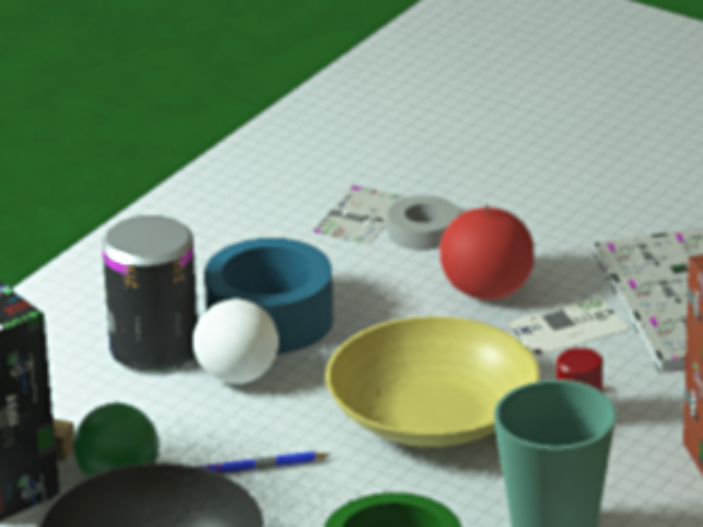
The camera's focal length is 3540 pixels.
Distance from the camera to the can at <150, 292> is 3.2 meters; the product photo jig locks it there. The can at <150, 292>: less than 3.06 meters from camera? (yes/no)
No.
